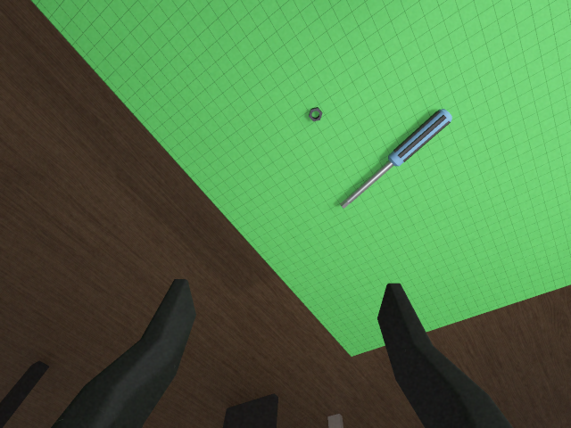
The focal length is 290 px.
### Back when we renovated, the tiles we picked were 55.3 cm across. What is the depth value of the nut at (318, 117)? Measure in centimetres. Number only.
30.8

